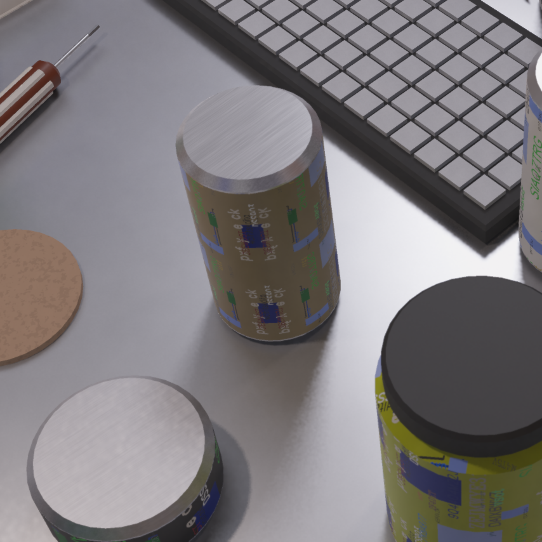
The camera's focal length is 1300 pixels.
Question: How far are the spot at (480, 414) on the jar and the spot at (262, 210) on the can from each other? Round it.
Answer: It comes to 15 cm.

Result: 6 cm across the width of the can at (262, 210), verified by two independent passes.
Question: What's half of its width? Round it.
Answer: It works out to 3 cm.

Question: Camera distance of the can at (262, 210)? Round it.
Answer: 54 cm.

